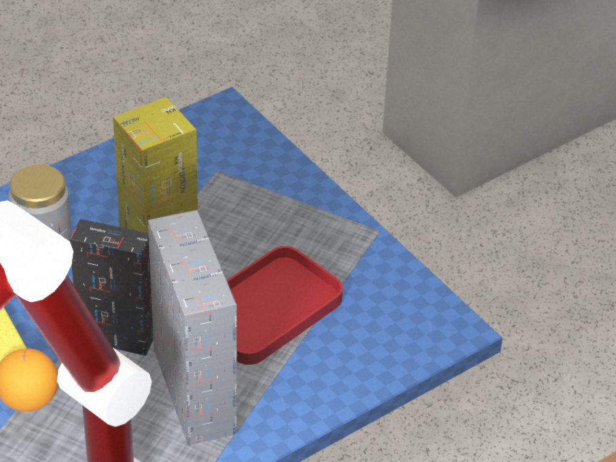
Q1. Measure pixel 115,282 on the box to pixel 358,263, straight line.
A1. 35 cm.

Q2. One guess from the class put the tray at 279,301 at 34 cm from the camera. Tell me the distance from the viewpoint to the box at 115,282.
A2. 208 cm.

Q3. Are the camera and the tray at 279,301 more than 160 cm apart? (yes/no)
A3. Yes.

